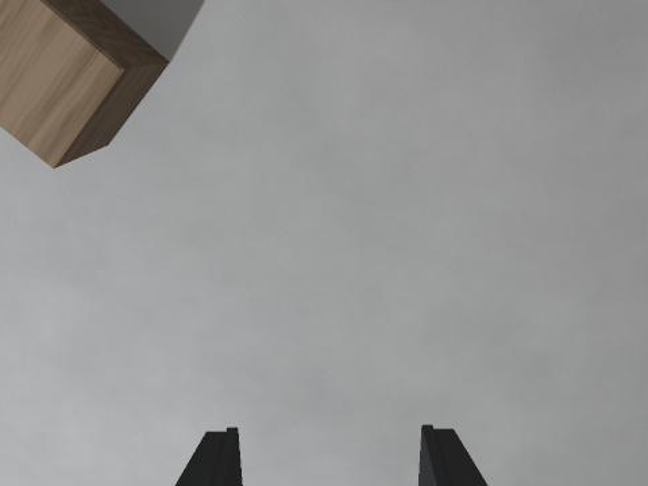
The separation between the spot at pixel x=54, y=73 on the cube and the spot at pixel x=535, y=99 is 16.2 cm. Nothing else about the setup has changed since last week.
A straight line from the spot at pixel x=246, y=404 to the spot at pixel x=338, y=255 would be 8.7 cm long.
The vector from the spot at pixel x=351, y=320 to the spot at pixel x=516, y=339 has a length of 7.1 cm.
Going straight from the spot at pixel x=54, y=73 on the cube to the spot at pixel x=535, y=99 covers 16.2 cm.
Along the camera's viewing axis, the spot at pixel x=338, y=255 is 22.8 cm out.
